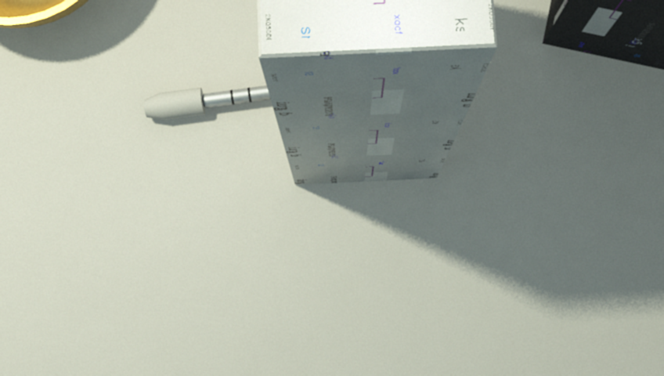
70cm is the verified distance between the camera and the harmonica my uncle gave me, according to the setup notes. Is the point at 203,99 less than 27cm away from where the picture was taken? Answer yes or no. No.
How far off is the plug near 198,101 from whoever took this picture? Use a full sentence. The distance between the lens and the plug near 198,101 is 40cm.
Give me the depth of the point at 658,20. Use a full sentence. The z-distance from the camera to the point at 658,20 is 36cm.
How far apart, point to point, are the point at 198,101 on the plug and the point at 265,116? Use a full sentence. The Euclidean distance from the point at 198,101 on the plug to the point at 265,116 measures 3cm.
